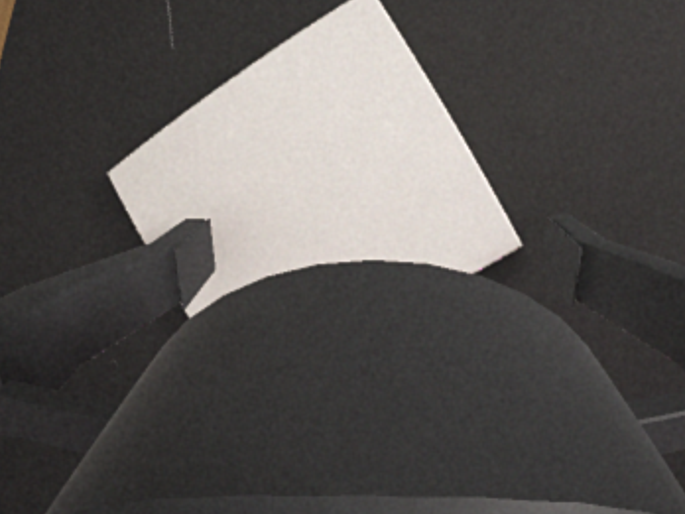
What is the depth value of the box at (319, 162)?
14.8cm
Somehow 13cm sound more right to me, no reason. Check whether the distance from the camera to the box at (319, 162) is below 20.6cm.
yes
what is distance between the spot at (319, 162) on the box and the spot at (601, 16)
10.8cm
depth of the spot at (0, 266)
21.8cm
